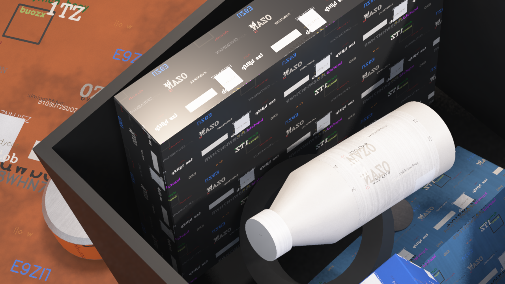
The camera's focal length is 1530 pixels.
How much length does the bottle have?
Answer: About 15.3 cm.
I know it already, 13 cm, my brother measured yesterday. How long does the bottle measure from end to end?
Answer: 13 cm.
